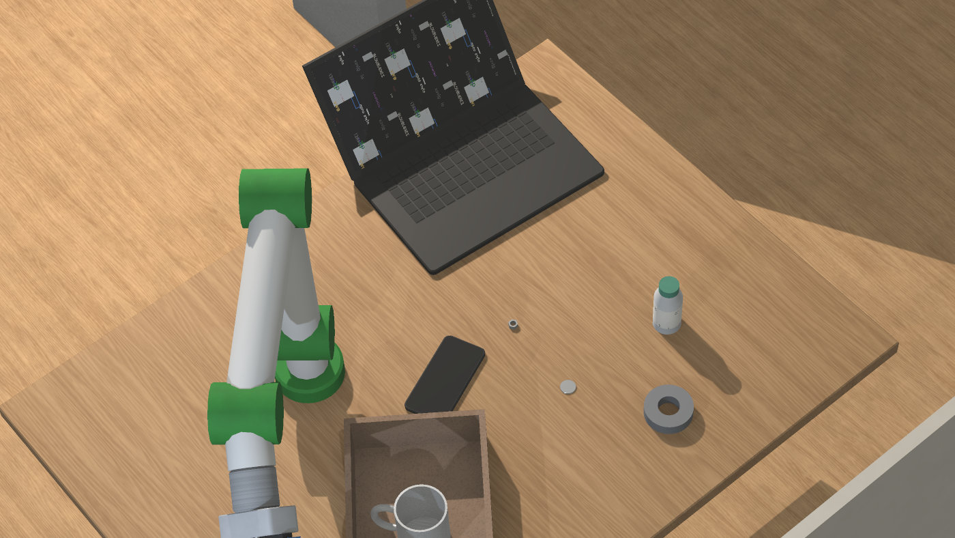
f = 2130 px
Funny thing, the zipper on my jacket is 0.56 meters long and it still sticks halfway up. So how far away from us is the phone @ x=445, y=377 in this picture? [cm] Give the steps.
Physical size ~ 6.7 cm
Edge pixels: (425, 368), (464, 390)
Size in pixels = sqrt((464 - 425)**2 + (390 - 368)**2) = 45 px
Distance = focal length * physical size / size in pixels = 2130 * 6.7 / 45 = 317.1 cm
